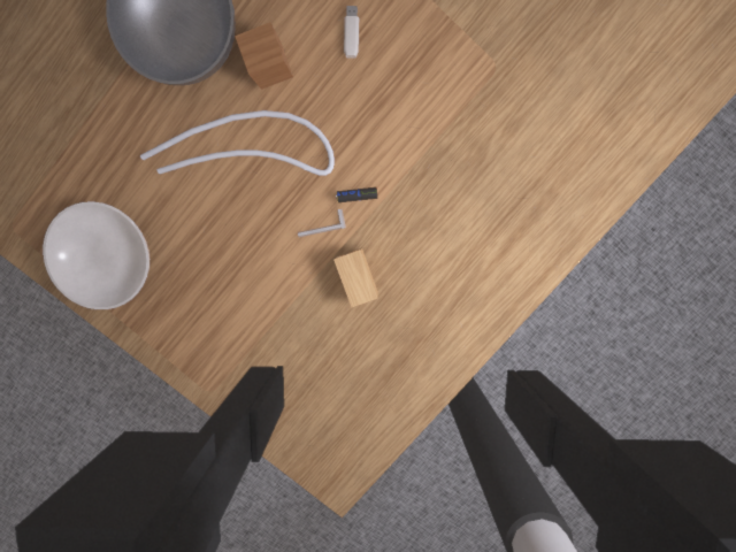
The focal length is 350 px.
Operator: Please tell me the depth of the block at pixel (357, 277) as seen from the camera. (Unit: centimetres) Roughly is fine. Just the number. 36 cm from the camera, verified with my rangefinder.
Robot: 36
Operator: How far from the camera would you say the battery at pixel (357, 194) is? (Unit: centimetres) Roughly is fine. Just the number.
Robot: 37
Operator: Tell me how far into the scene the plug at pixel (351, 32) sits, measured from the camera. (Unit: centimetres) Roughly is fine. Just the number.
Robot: 35
